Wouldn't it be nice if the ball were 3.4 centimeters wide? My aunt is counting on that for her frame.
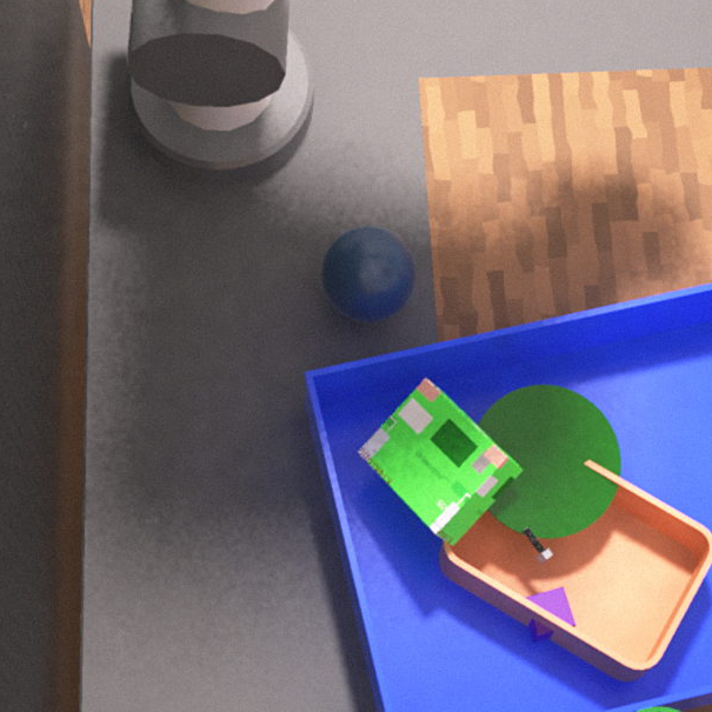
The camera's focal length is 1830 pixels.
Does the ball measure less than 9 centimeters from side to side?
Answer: yes
